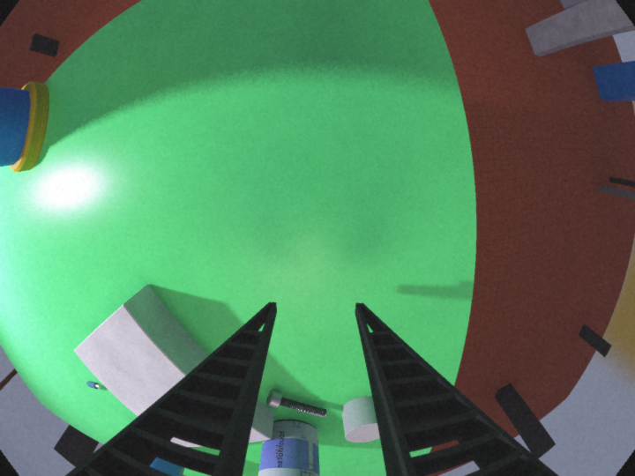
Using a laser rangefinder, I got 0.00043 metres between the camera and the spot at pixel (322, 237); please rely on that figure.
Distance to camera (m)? That 0.00043 metres doesn't fit this picture. I'd estimate 0.129 metres.
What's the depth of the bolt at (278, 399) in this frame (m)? roughly 0.15 metres
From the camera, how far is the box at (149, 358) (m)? roughly 0.116 metres
